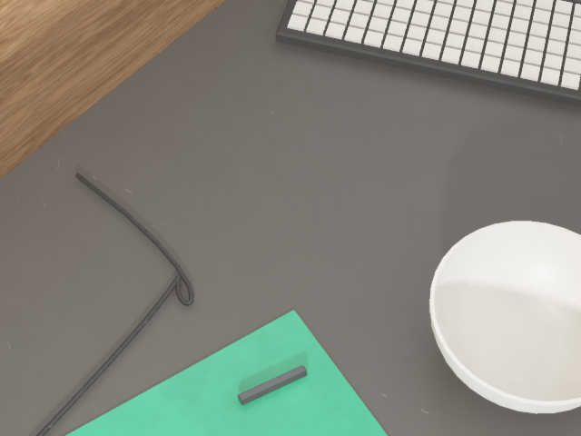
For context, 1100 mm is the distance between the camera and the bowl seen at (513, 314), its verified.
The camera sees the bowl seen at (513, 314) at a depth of 1100 mm.
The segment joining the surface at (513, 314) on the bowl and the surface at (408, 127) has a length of 254 mm.
